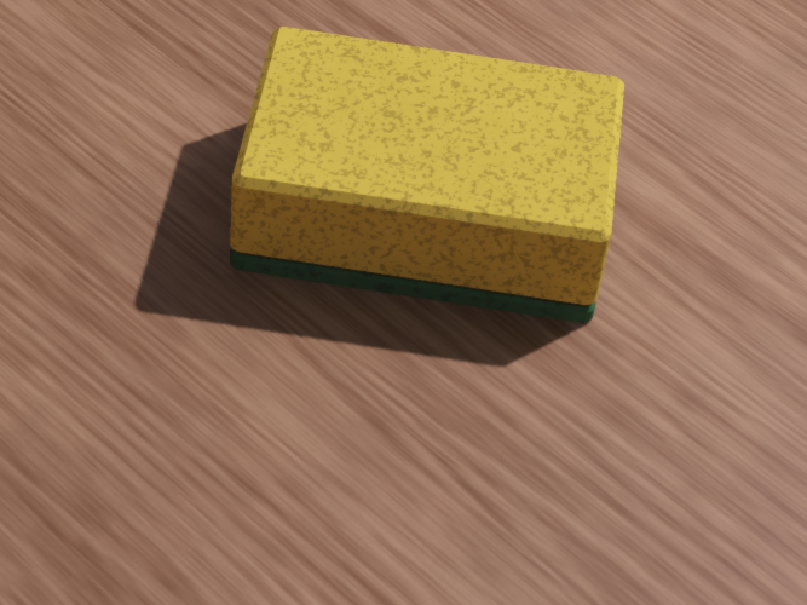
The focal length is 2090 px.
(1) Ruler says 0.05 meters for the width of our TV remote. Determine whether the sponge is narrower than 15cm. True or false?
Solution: True
